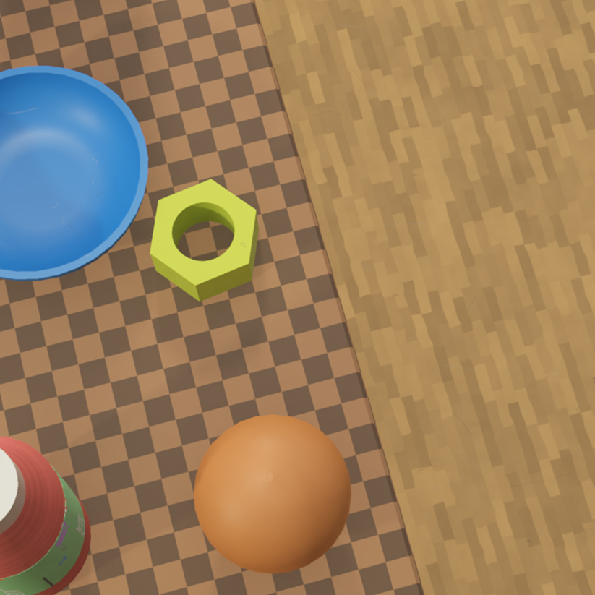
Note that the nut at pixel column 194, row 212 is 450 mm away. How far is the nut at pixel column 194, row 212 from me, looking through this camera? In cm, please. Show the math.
Depth = 45.0 cm (as stated)
Answer: 45.0 cm
